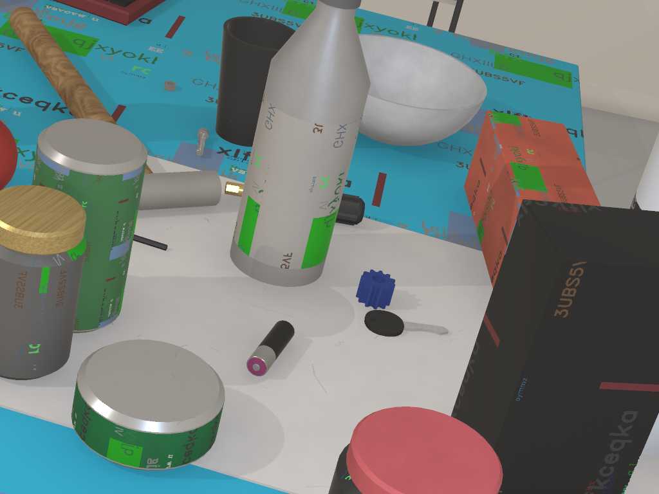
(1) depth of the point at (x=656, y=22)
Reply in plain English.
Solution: The z-distance from the camera to the point at (x=656, y=22) is 350.9 centimeters.
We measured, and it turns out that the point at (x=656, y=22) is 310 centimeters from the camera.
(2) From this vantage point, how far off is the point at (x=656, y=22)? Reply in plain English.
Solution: Seen from the camera, the point at (x=656, y=22) lies at a depth of 310 centimeters.
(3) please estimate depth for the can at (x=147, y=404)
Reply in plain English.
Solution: The z-distance from the camera to the can at (x=147, y=404) is 67.8 centimeters.
